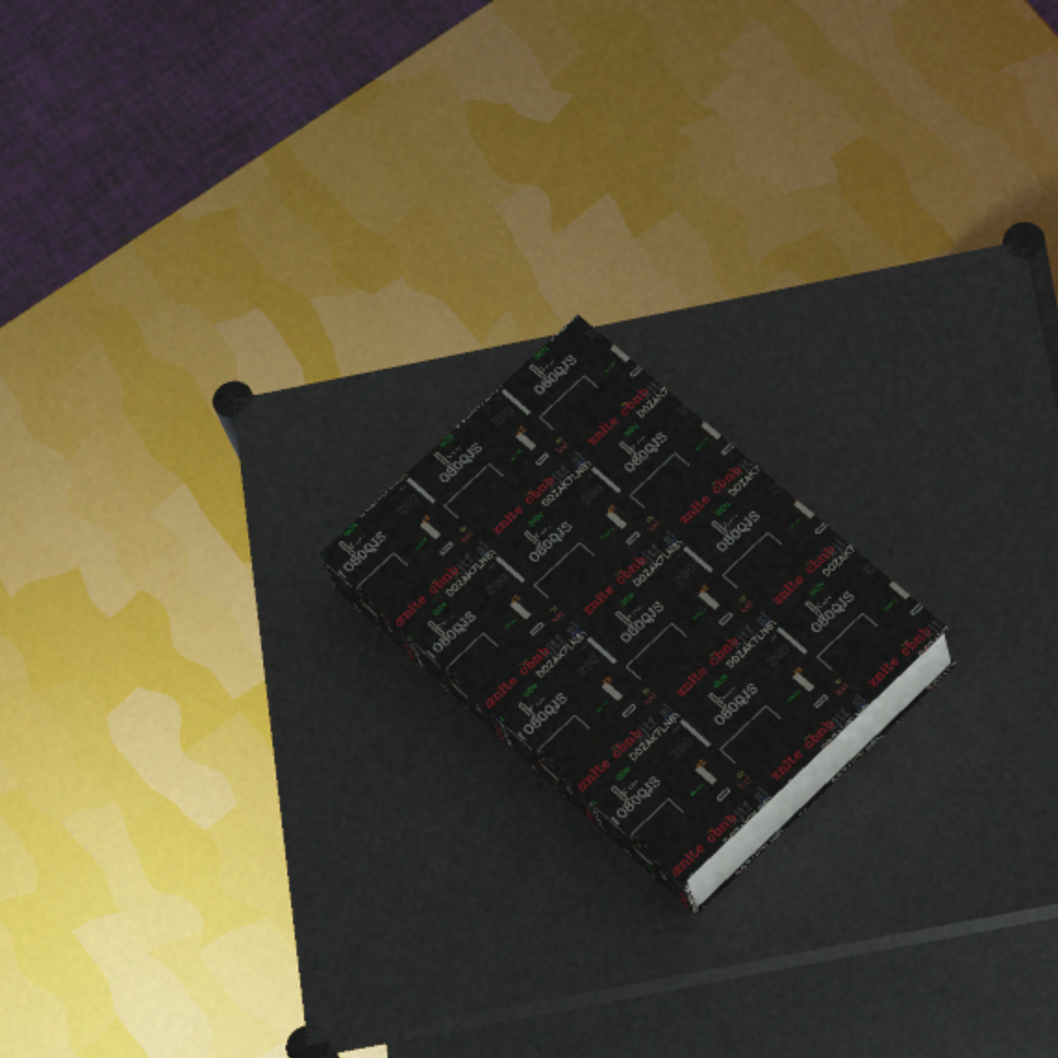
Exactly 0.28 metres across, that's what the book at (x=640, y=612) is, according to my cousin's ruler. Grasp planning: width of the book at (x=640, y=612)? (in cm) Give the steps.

Real span ≈ 28.0 cm (your figure)
So the width is 28.0 cm.
